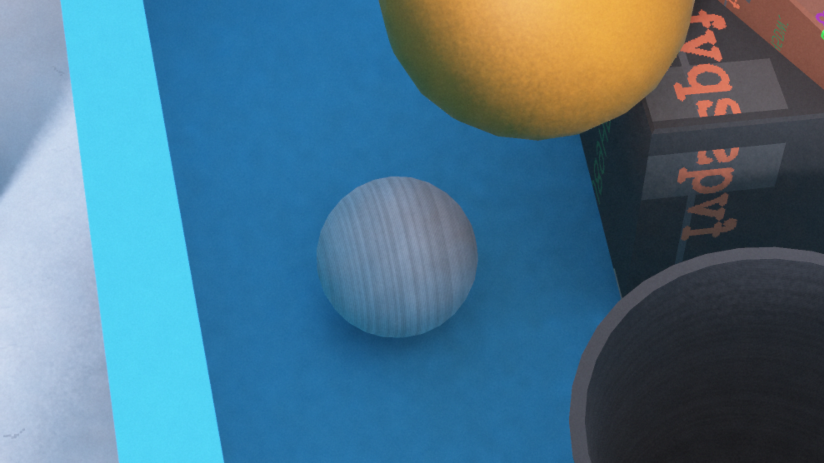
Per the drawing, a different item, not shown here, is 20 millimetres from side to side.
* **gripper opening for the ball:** 39 millimetres
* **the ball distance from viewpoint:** 378 millimetres
